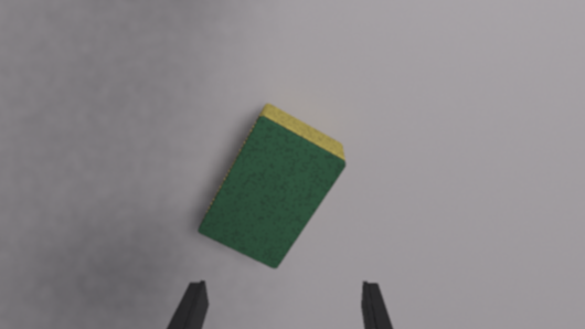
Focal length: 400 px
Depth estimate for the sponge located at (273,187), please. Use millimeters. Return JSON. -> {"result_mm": 277}
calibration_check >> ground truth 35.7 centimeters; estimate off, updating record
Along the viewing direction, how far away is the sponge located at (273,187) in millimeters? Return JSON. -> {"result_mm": 357}
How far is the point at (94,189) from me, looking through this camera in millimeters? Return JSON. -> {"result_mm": 426}
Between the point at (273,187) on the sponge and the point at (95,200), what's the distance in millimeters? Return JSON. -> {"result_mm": 206}
